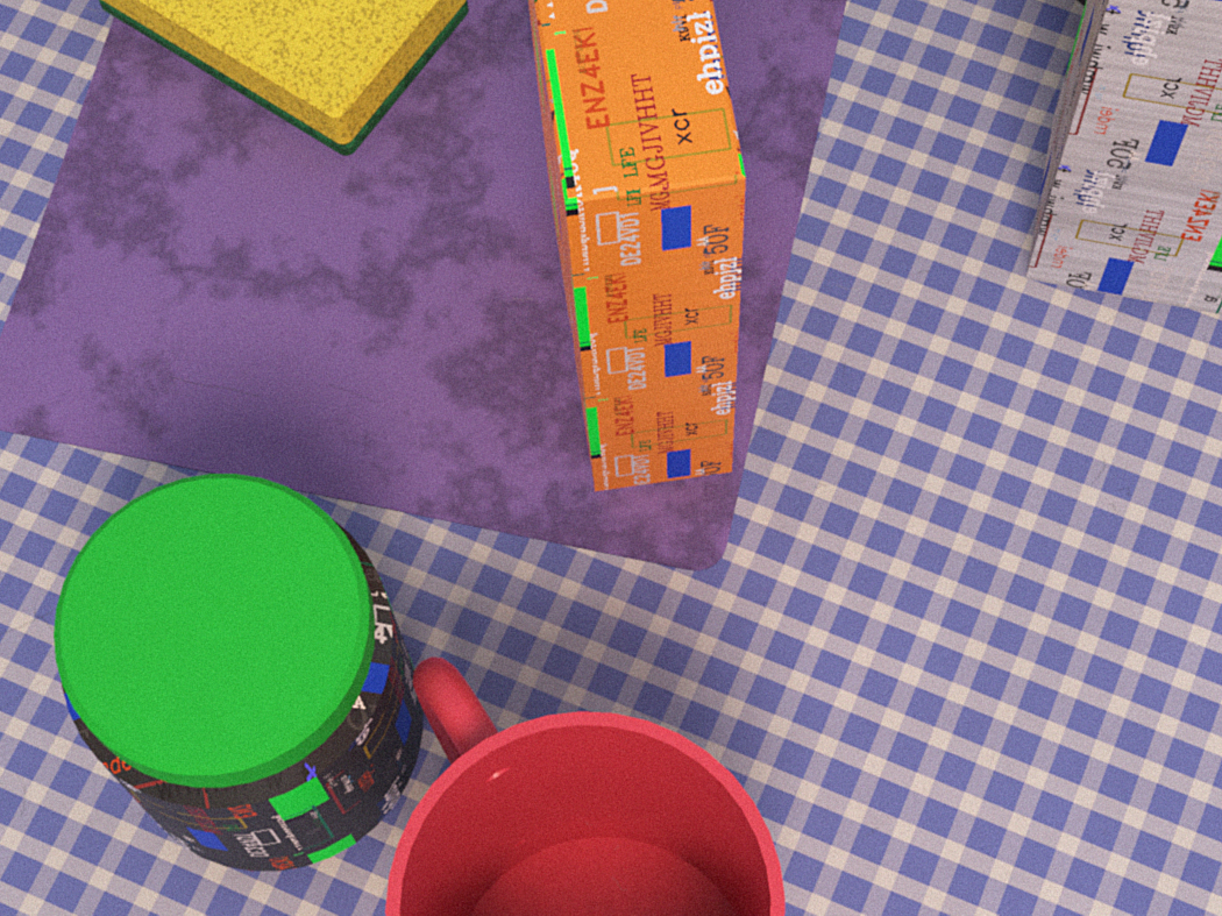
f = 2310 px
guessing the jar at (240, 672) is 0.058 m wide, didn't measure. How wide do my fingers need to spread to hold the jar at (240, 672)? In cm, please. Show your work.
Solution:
Depth ~ 53.9 cm
Edges: (121, 784), (367, 556)
Size in pixels = sqrt((367 - 121)**2 + (784 - 556)**2) = 335 px
Physical size = depth * size in pixels / focal length = 53.9 * 335 / 2310 = 7.8 cm
